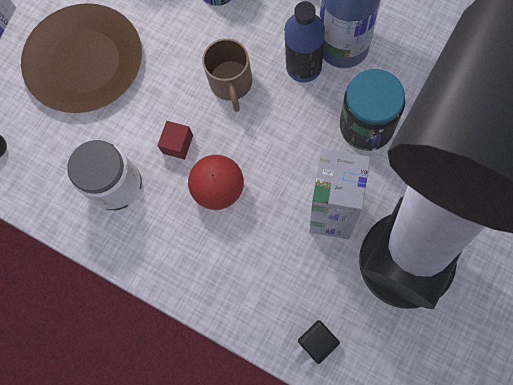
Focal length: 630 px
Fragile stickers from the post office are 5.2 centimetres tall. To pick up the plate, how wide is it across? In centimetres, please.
19.8 centimetres
